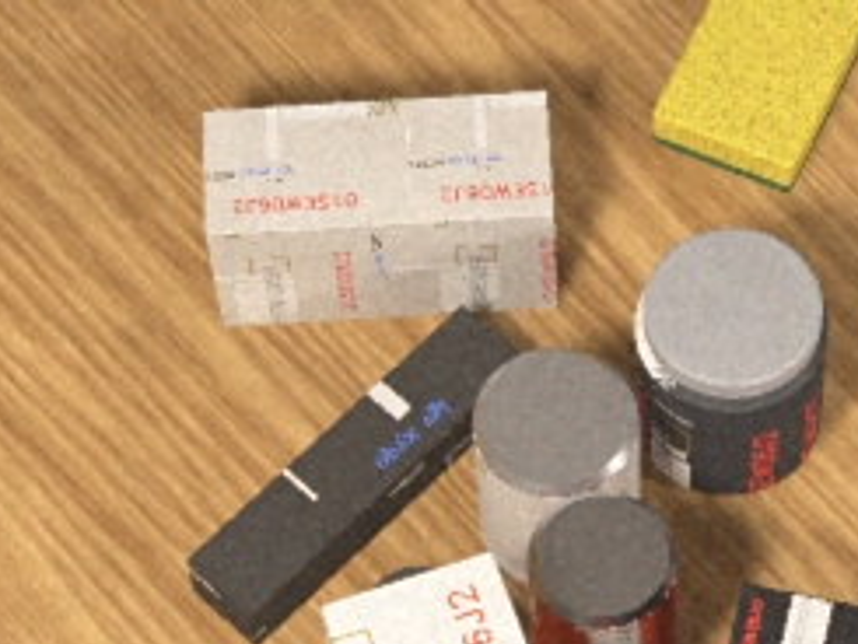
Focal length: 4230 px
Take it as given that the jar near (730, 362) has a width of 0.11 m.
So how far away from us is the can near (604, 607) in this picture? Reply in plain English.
Depth: 2.37 m.
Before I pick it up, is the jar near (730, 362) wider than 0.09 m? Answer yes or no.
Yes.
